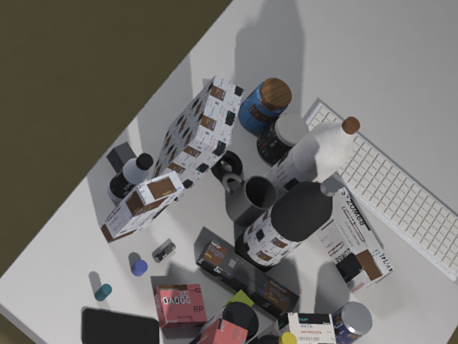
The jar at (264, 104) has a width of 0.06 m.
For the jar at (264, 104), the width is 0.06 m.
